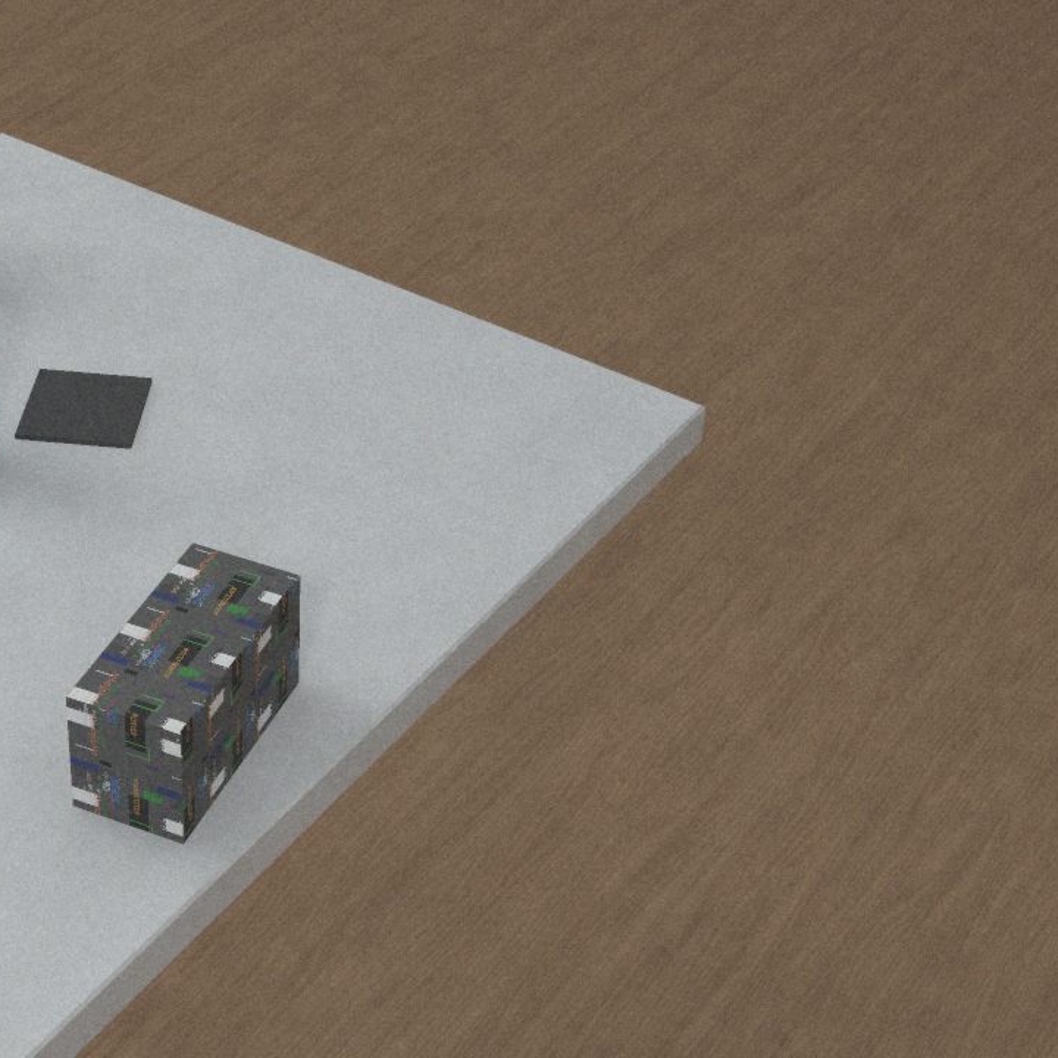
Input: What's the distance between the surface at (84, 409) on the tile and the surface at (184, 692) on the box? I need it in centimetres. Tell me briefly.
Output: It's about 36 cm.
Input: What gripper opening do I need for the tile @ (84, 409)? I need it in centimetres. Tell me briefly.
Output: That'd be about 7.3 cm.
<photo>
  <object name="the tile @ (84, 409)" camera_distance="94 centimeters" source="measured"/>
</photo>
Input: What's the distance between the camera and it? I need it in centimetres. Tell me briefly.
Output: 94 cm from the camera.
